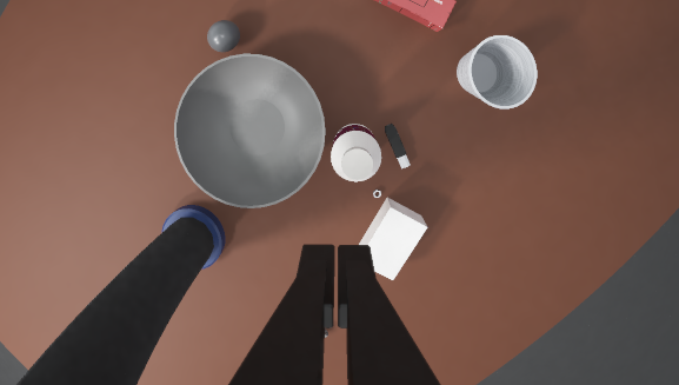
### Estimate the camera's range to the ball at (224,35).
Maybe 426 millimetres.

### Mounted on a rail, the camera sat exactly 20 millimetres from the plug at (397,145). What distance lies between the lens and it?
20 millimetres can't be right. It looks like about 485 millimetres.

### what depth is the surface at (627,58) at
It's about 452 millimetres away.

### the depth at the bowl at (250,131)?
490 millimetres.

